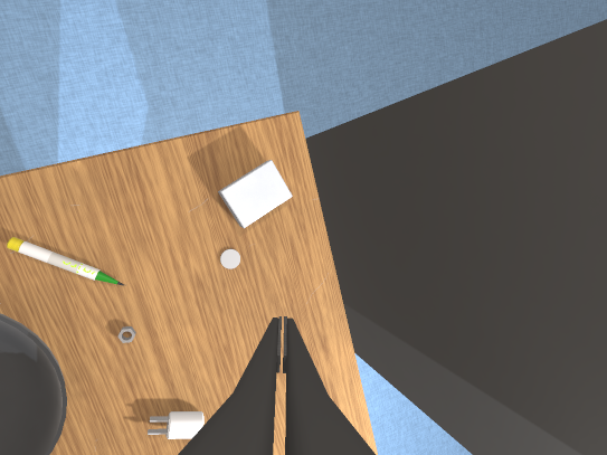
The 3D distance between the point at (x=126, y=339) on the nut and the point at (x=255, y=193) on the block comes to 0.177 m.
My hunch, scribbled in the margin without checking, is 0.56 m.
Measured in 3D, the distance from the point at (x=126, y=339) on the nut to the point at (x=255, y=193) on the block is 0.177 m.
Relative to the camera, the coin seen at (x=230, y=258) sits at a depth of 0.348 m.
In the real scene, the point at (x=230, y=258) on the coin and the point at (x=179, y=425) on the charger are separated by 0.163 m, point to point.
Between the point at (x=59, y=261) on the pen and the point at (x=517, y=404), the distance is 0.705 m.
